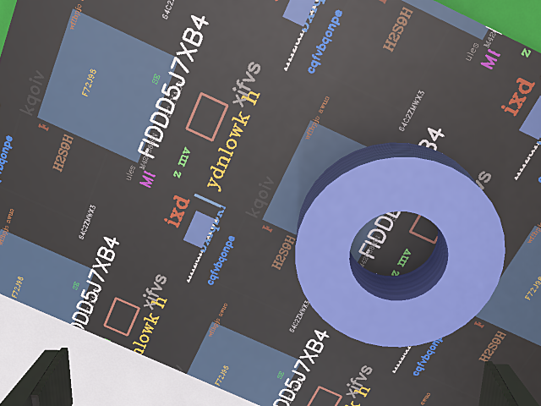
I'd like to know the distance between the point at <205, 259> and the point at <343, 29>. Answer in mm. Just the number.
95
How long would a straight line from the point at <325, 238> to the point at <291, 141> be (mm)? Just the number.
36
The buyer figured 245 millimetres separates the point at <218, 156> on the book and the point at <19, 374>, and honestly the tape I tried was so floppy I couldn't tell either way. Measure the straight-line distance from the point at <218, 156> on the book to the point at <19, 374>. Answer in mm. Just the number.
140
